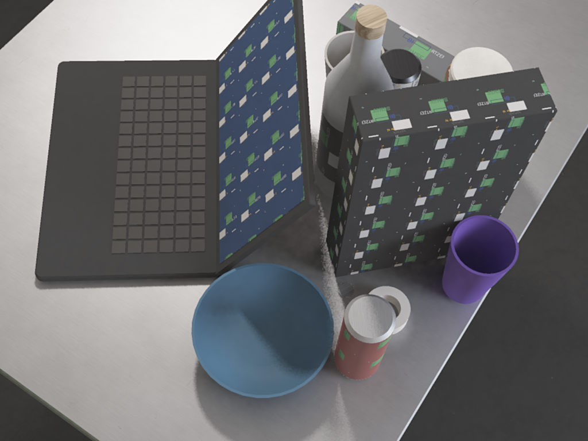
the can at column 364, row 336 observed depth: 0.829 m
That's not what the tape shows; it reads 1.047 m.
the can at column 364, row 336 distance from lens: 1.047 m
